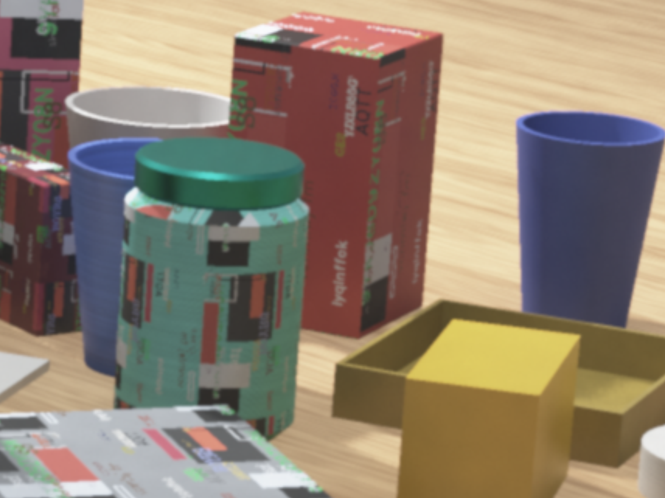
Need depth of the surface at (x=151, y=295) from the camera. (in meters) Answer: 1.64
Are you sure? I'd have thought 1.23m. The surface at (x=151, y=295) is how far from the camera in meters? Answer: 1.64
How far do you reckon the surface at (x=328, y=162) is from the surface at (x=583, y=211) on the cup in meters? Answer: 0.12
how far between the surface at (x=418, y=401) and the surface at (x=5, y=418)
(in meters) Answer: 0.16
